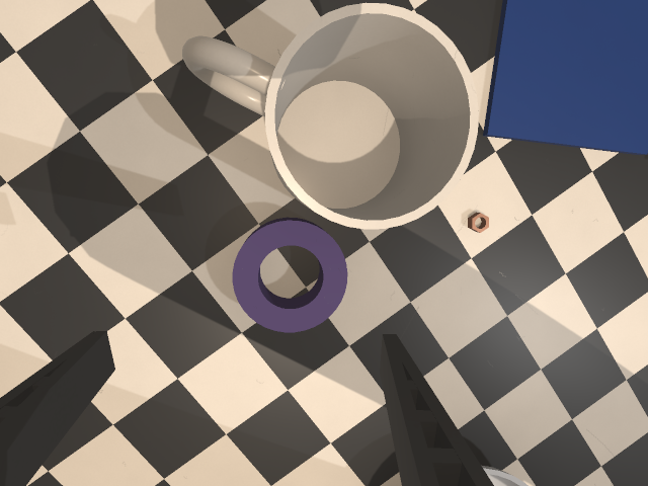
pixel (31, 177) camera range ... 7.1 inches
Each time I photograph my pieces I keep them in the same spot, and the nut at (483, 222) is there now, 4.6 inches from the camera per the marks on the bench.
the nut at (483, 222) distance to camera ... 4.6 inches
